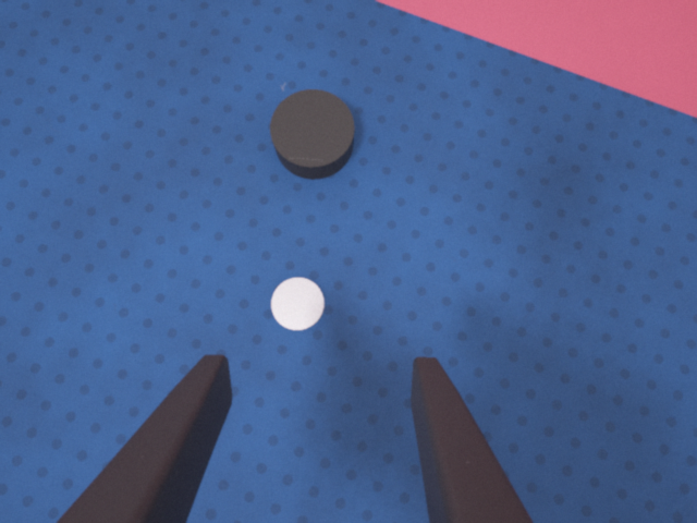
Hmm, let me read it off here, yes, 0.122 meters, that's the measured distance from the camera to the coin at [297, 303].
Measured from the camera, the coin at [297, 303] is 0.122 meters away.
